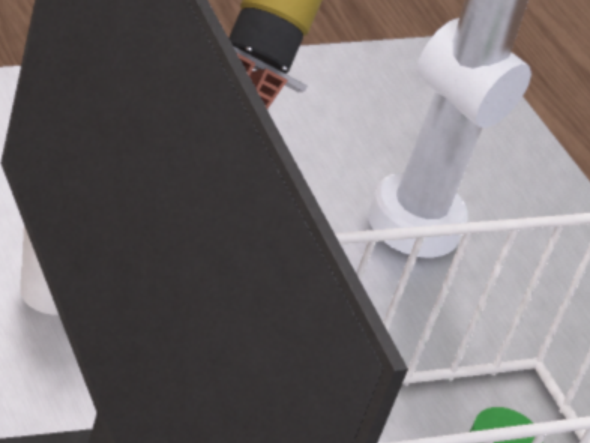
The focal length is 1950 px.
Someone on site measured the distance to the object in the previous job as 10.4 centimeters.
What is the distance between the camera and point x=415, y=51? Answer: 214.2 centimeters
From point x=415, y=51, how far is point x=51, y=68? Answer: 75 centimeters
